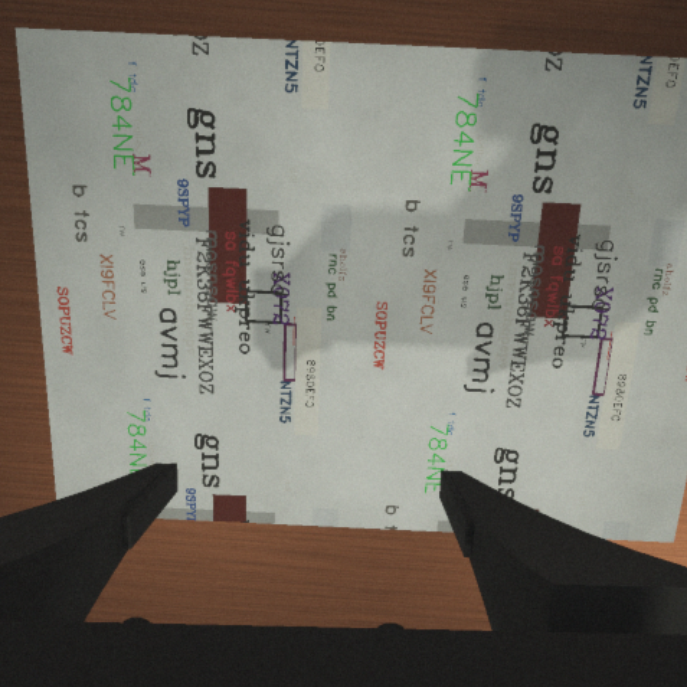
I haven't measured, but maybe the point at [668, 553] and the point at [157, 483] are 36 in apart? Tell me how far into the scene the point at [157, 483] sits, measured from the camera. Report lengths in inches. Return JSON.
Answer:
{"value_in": 4.3}
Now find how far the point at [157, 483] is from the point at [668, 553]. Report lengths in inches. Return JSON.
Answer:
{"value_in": 9.2}
